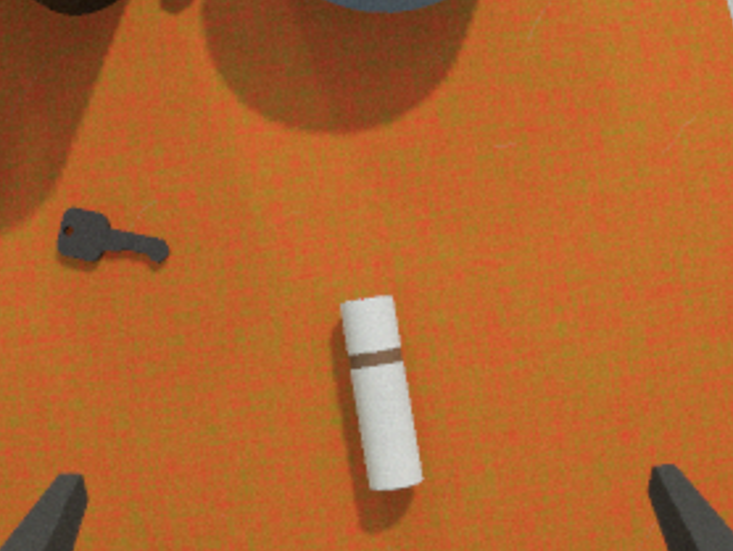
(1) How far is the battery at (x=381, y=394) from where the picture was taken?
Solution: approx. 28.6 cm
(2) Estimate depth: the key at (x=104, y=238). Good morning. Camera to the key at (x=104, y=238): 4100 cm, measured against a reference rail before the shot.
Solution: It looks closer to 30.6 cm, so I'd double-check that 4100 cm.
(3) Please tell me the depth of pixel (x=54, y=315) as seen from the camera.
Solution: approx. 30.8 cm
